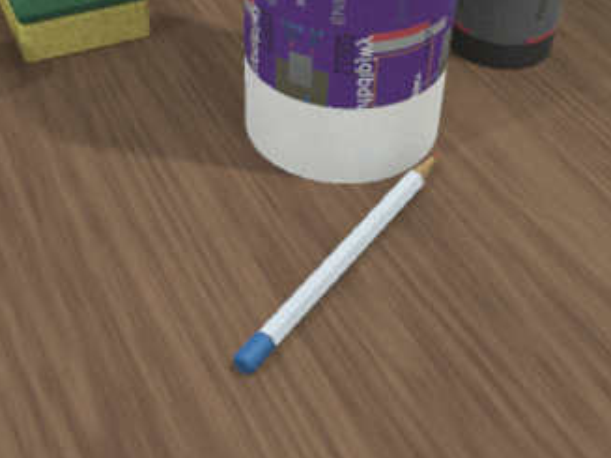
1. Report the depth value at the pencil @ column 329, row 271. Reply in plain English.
I'd estimate 14.5 in.
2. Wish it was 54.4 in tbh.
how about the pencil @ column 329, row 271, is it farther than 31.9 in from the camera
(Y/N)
N.
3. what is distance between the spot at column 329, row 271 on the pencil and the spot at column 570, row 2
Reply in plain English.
Around 9.8 in, point to point.
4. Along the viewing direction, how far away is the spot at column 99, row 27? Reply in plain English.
Looks like 18.7 in.
